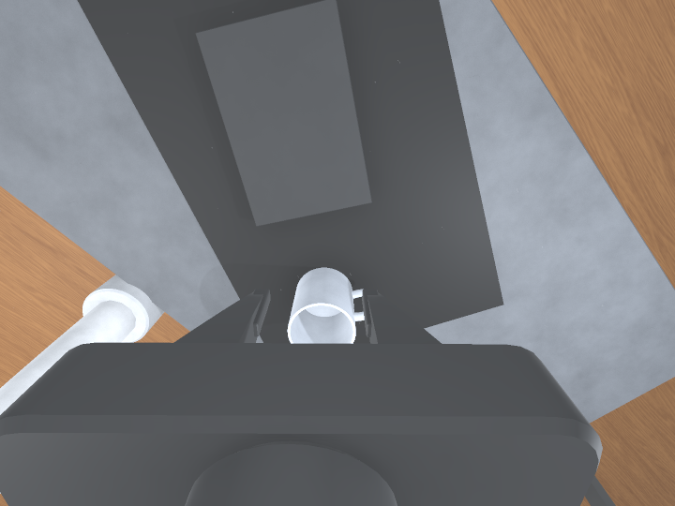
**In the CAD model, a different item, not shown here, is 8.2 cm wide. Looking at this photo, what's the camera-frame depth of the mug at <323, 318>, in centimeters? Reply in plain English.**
Along the camera's viewing axis, the mug at <323, 318> is 49.5 cm out.

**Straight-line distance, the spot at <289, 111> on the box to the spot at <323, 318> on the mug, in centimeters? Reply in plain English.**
Measured point to point, the spot at <289, 111> on the box and the spot at <323, 318> on the mug are 27.5 cm apart.

